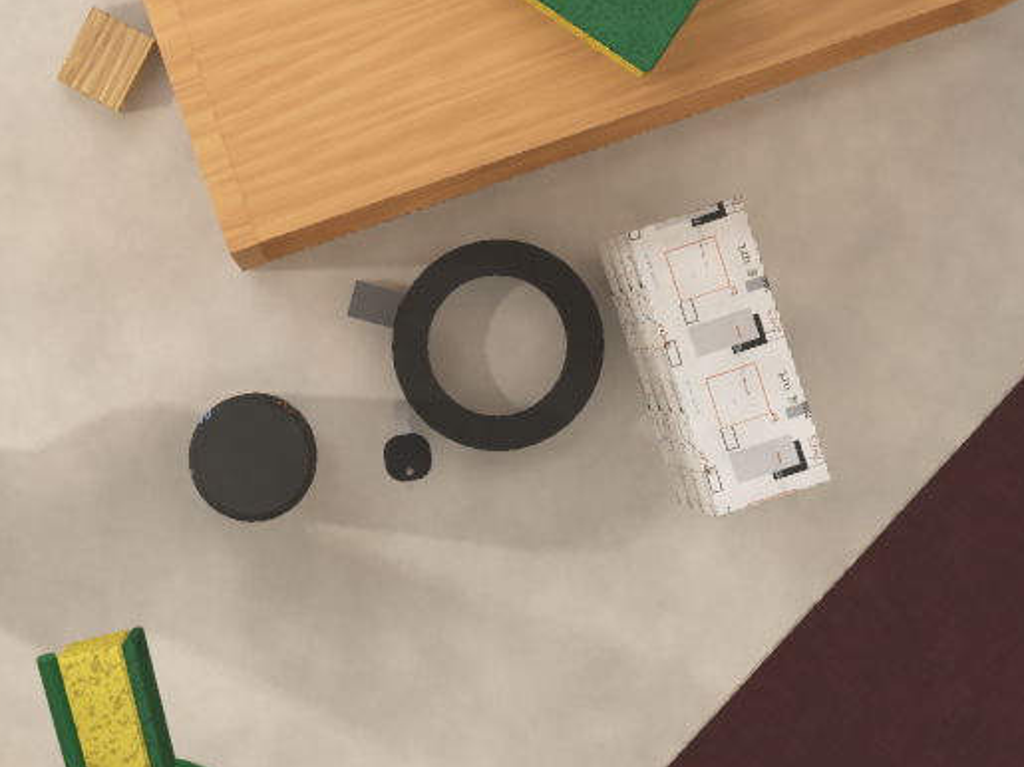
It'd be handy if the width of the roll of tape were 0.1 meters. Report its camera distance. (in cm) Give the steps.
Actual size ≈ 11.3 cm
Opposite edges: (424, 419), (573, 270)
Apparent size = √((573 − 424)² + (419 − 270)²) = 211 px
Focal length ≈ 4050 px
Distance from the camera = focal length × actual size ÷ apparent size = 4050 × 11.3 ÷ 211 = 216.9 cm
